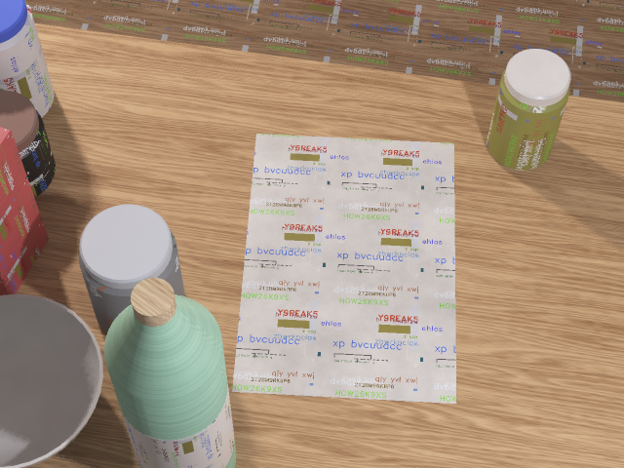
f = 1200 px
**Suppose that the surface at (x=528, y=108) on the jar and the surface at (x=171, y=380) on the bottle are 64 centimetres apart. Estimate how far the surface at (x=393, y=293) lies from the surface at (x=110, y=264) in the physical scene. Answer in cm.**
Between the surface at (x=110, y=264) and the surface at (x=393, y=293), the distance is 37.6 centimetres.

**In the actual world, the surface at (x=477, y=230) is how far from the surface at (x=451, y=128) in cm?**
The segment joining the surface at (x=477, y=230) and the surface at (x=451, y=128) has a length of 16.8 centimetres.

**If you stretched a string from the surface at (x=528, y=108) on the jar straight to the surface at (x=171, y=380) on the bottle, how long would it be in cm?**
In the real scene, the surface at (x=528, y=108) on the jar and the surface at (x=171, y=380) on the bottle are separated by 64 centimetres, point to point.

